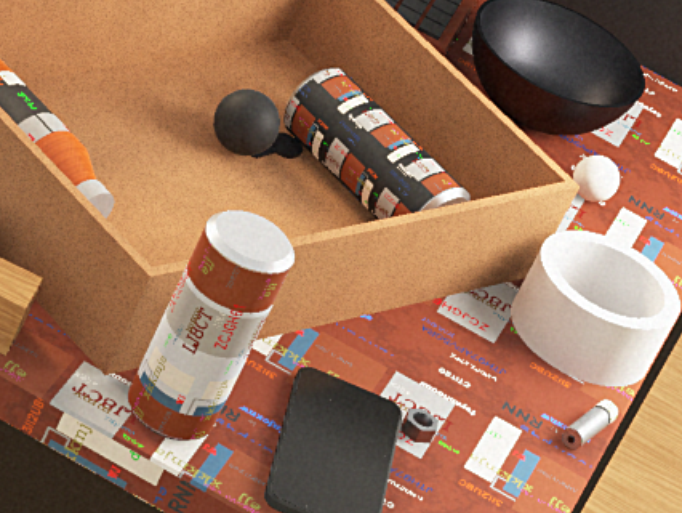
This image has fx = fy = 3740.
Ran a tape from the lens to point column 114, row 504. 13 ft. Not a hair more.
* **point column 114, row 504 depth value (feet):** 13
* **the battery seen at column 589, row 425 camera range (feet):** 9.8
